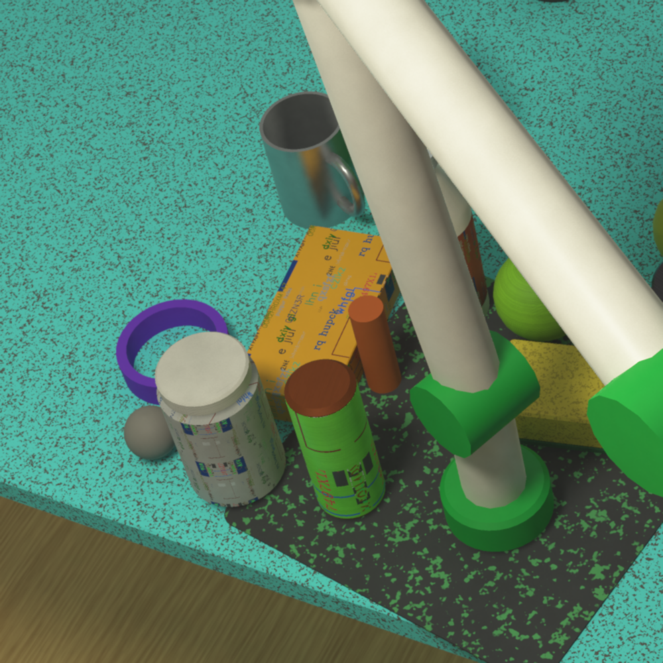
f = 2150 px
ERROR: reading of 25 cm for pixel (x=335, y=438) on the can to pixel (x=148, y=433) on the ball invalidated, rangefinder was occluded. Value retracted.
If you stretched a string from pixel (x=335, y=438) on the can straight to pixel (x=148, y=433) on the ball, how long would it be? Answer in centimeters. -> The distance is about 19 cm.
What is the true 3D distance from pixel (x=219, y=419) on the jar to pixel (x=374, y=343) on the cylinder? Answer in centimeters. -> Straight line: 15 cm.
